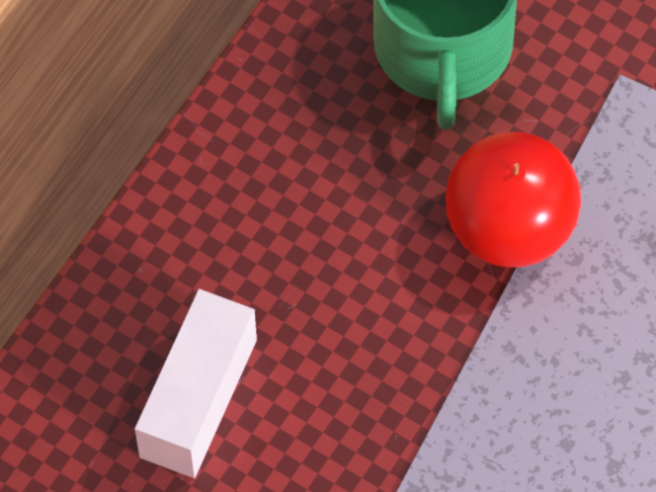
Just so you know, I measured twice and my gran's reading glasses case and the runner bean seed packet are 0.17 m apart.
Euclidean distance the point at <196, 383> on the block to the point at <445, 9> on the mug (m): 0.3
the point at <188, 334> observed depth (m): 1.94
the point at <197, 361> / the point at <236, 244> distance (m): 0.1
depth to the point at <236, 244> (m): 2.02
